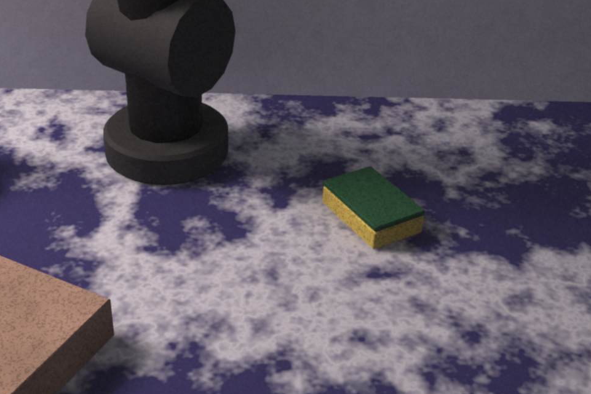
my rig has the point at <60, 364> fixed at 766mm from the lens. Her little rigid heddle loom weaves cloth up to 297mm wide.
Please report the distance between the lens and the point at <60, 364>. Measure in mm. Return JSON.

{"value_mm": 766}

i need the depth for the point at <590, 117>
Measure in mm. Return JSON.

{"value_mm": 1253}

